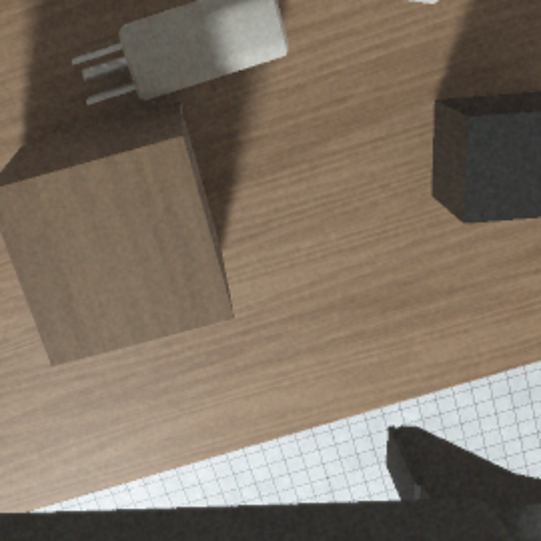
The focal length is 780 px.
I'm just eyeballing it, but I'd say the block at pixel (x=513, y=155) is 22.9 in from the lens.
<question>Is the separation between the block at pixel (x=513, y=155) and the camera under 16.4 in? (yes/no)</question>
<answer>Yes.</answer>
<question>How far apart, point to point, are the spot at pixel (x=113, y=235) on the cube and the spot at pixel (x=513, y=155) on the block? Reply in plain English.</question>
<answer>Estimated: 4.9 in.</answer>
